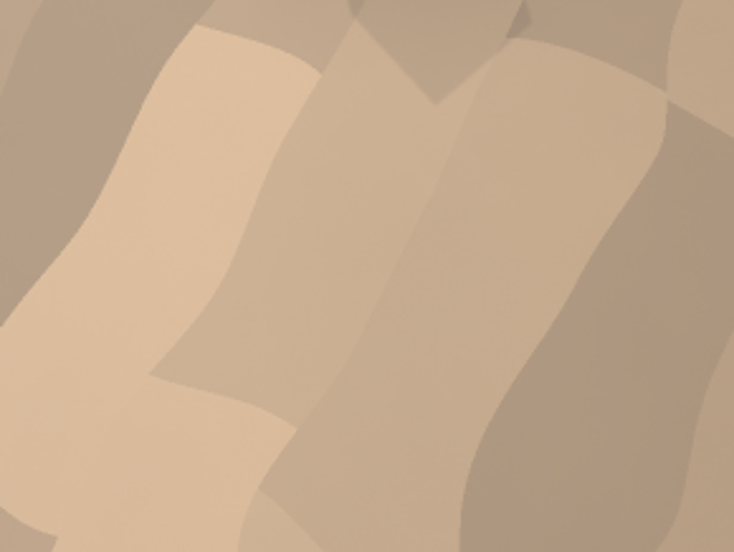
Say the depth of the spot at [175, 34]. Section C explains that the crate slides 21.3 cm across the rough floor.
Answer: 33.2 cm
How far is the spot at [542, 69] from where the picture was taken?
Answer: 32.3 cm
